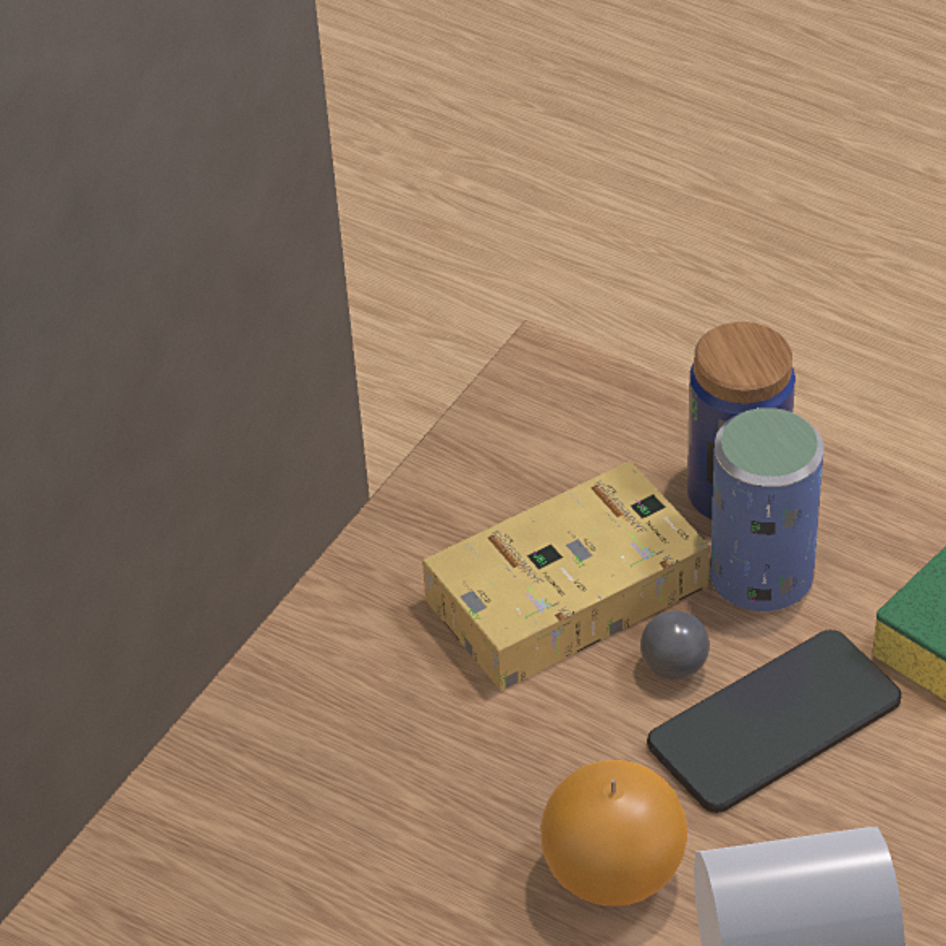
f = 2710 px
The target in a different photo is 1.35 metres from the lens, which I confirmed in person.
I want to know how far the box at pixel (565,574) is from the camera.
Approximately 1.67 metres.
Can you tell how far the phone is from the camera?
The depth is 1.65 metres.
